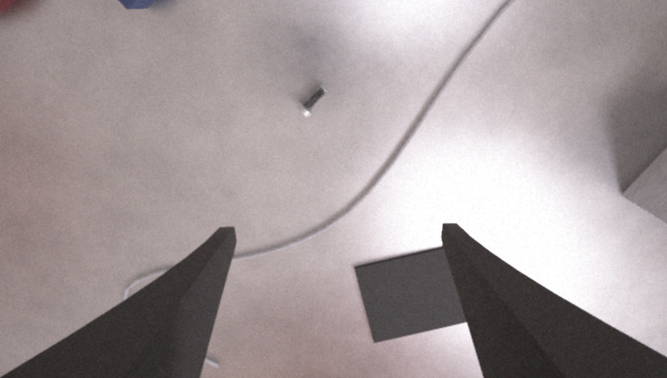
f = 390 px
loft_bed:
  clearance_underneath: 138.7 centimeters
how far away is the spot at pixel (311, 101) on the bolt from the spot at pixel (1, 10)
about 18.7 centimeters
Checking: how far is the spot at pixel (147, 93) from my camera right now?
about 25.7 centimeters
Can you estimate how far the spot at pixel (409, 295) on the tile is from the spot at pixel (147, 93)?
about 25.8 centimeters
